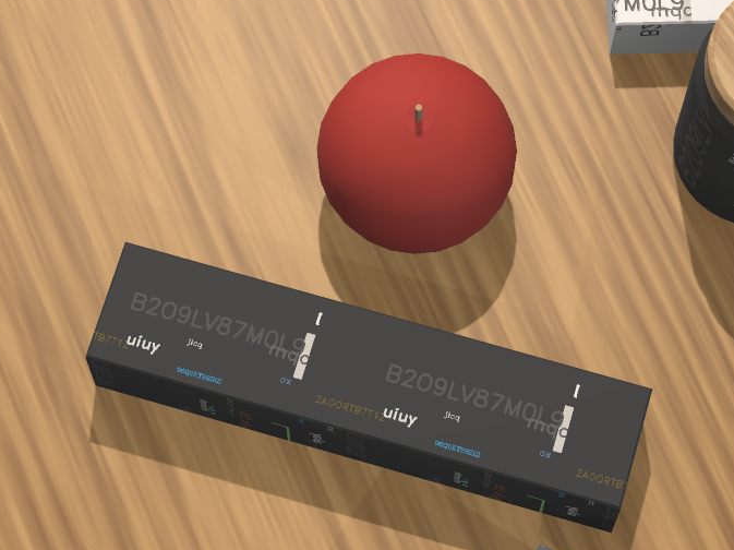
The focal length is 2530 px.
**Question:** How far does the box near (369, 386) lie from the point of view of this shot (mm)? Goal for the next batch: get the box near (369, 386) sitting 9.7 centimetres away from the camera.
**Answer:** 915

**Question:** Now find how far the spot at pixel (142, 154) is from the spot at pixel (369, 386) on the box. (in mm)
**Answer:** 143

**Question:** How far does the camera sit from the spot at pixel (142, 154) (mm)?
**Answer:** 986

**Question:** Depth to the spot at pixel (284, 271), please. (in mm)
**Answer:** 970

